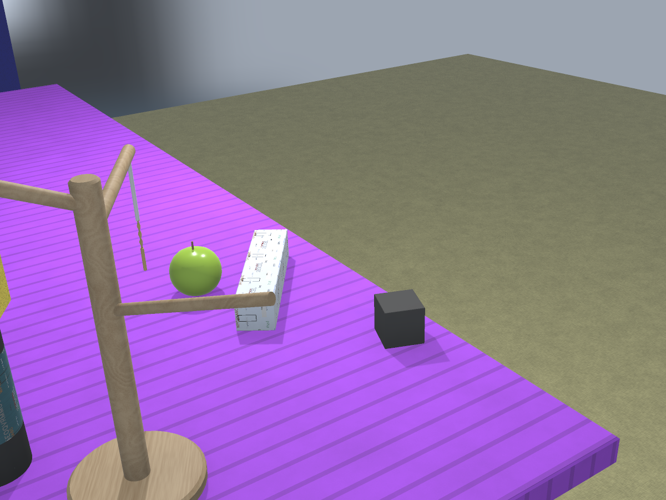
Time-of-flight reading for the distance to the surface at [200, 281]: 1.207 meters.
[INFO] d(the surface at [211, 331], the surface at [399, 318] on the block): 0.286 meters.
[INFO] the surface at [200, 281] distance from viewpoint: 1.207 meters.
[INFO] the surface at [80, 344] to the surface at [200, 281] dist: 0.203 meters.
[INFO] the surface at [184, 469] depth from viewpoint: 0.843 meters.
